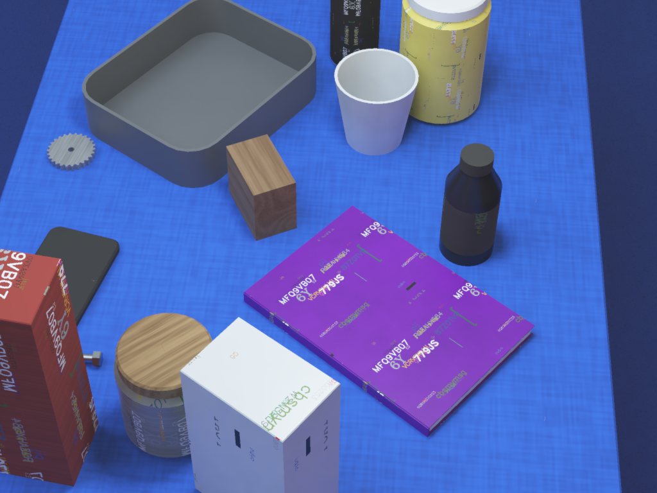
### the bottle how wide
2 inches

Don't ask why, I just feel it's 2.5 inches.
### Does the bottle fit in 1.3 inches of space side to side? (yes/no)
No

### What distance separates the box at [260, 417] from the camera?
35.7 inches

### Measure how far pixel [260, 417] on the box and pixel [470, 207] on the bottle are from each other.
13.5 inches

